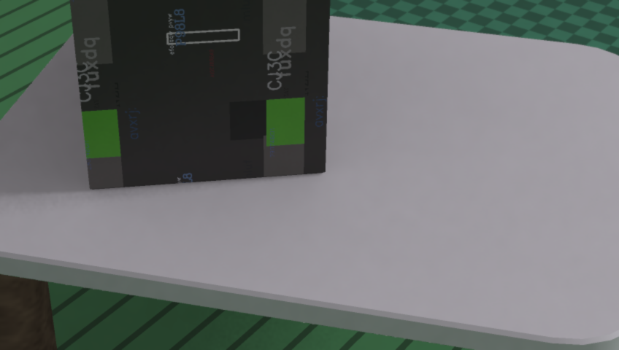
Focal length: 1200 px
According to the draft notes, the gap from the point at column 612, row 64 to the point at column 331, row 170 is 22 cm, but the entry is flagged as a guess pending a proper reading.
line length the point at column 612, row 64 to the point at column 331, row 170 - 12 cm.
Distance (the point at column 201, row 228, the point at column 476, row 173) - 8 cm.
